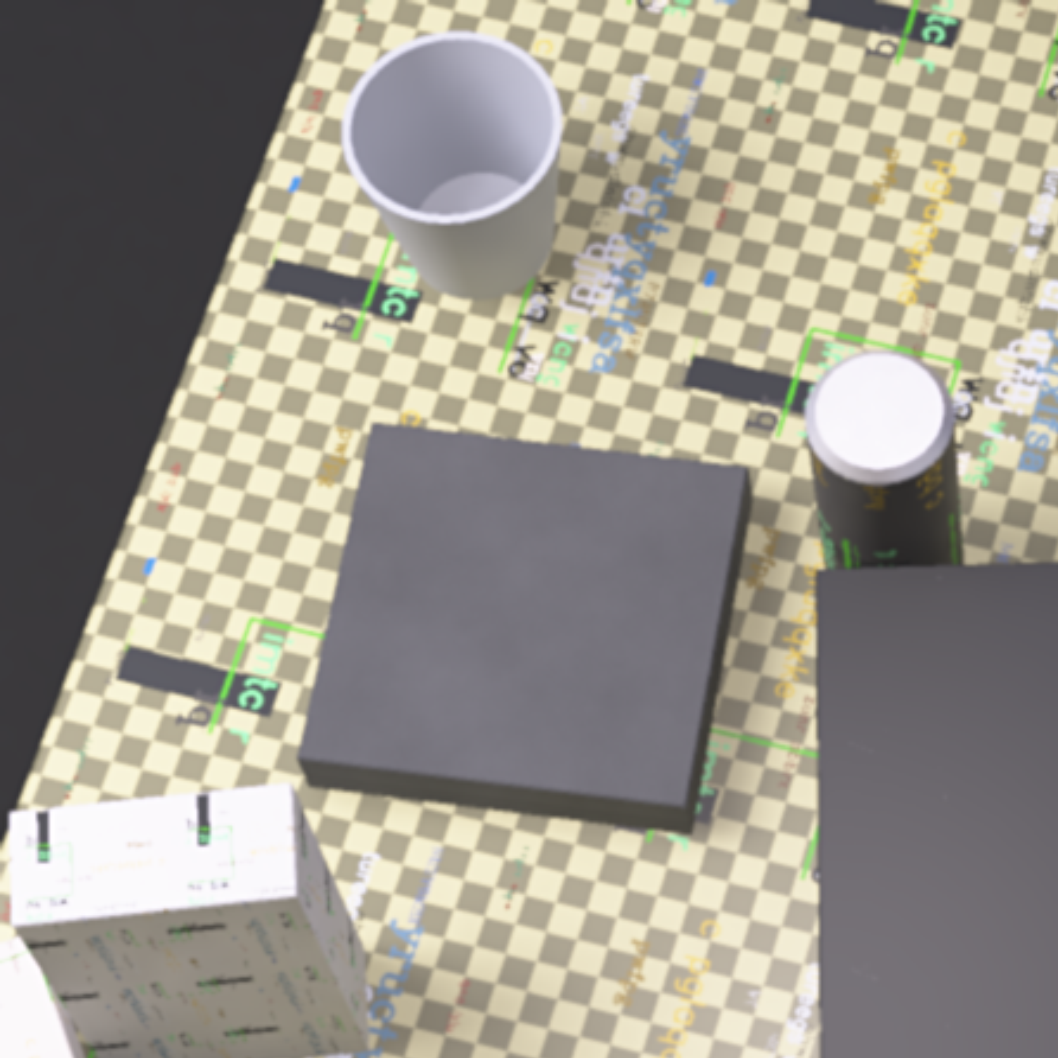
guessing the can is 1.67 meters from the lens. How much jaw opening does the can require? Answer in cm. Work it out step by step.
Distance: about 157.9 cm
Edge pixels: (812, 463), (957, 454)
Span in pixels = sqrt((957 - 812)^2 + (463 - 454)^2) = 145 px
Focal length: about 4470 px
True span = distance * span in pixels / focal length = 157.9 * 145 / 4470 = 5.1 cm
